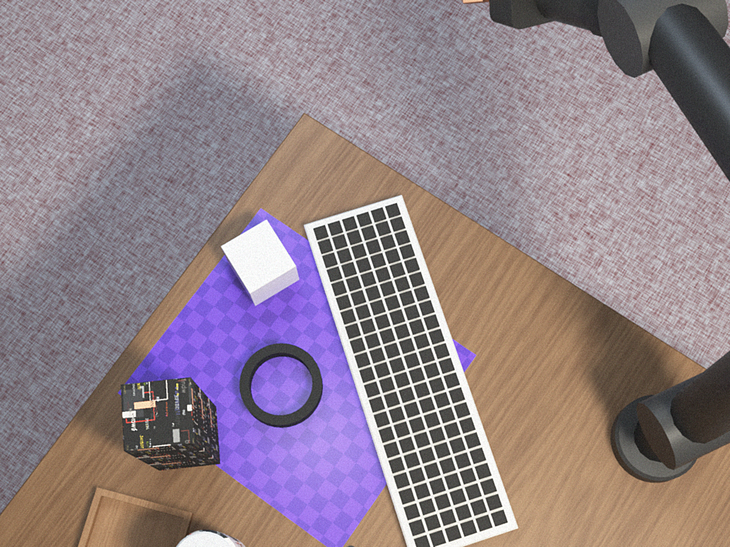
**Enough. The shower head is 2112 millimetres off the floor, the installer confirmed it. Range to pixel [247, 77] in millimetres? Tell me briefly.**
Roughly 2176 millimetres.

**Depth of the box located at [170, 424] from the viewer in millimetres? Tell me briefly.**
That's 1172 millimetres.

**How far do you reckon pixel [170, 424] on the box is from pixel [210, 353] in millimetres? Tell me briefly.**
It's about 231 millimetres.

